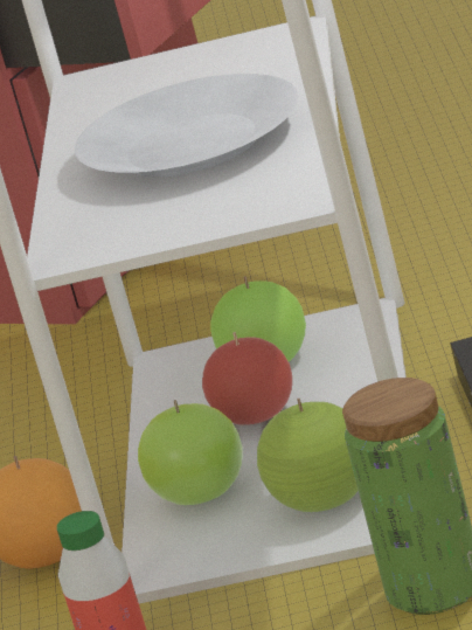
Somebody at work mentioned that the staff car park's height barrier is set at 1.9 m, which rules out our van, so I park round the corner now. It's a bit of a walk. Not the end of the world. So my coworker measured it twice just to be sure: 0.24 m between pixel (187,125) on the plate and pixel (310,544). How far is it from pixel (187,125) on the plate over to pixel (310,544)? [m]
0.24 m
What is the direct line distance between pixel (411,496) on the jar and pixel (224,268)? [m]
approx. 0.5 m
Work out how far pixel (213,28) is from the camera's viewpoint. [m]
approx. 2.28 m
